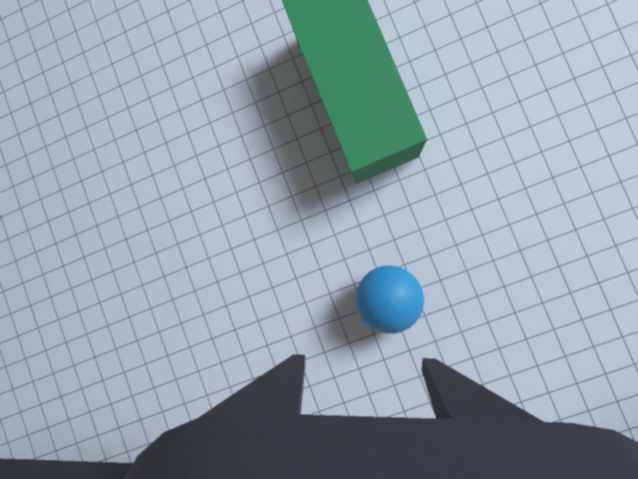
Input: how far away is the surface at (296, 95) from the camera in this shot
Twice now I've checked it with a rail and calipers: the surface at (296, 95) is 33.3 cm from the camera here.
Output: 33.3 cm.
